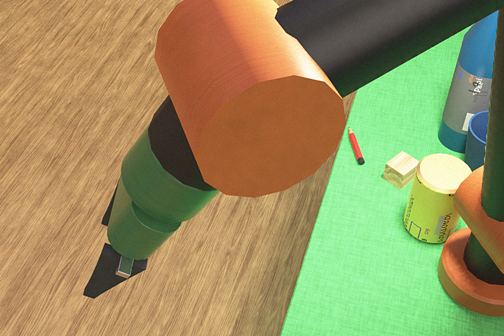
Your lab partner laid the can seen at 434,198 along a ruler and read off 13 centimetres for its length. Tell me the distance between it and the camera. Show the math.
True size = 13.0 cm (from the question)
Edges: (425, 241), (447, 154)
Size in the image = sqrt((447 - 425)^2 + (241 - 154)^2) = 90 px
Focal length: about 680 px
Depth = focal length * true size / size in the image = 680 * 13.0 / 90 = 98.2 cm
